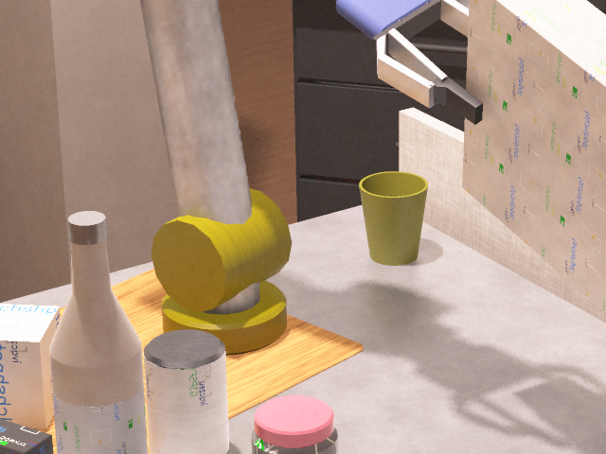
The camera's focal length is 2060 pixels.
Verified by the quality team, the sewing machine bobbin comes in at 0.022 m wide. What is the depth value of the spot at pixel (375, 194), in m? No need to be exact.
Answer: 2.3 m.
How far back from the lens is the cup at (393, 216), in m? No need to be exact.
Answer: 2.2 m.
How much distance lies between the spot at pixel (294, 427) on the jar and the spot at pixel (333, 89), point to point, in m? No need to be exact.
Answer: 1.7 m.
